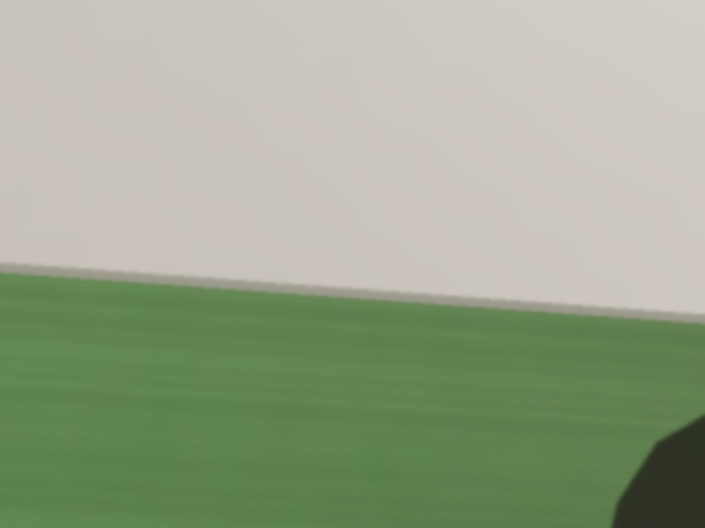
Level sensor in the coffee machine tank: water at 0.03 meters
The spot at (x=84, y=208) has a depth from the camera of 0.36 meters.
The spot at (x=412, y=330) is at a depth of 0.36 meters.
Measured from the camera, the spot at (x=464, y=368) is 0.36 meters away.
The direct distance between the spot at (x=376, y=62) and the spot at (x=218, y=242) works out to 0.07 meters.
